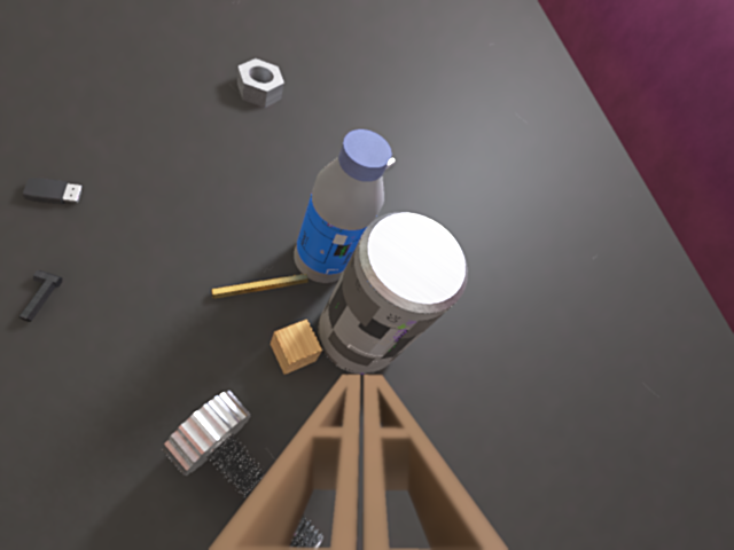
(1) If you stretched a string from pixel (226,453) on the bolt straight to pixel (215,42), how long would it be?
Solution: Approximately 16 inches
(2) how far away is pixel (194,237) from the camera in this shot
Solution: Approximately 13.9 inches
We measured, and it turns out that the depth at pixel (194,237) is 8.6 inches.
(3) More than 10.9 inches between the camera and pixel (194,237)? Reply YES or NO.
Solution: NO
